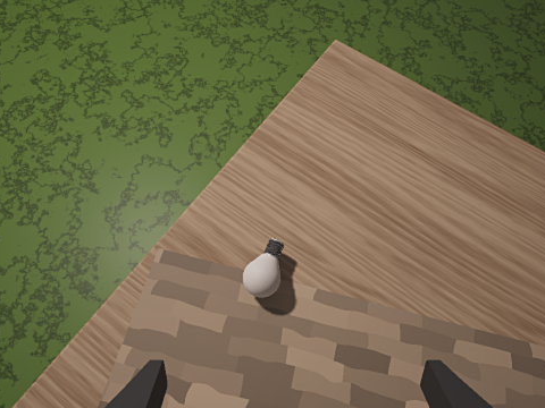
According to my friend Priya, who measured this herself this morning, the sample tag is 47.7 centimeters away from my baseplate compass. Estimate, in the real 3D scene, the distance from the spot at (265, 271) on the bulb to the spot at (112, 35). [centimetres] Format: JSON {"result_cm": 155.4}
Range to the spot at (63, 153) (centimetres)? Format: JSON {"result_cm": 119.4}
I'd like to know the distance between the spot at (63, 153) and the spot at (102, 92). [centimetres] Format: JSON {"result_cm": 28.6}
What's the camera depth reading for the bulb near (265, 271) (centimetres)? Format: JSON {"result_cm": 21.8}
